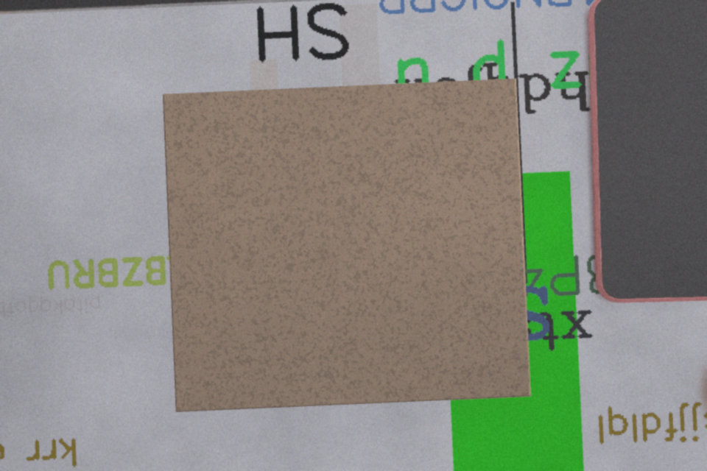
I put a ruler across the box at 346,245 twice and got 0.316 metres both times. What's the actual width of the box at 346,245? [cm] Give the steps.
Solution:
Physical span ≈ 31.6 cm (given)
Answer: 31.6 cm
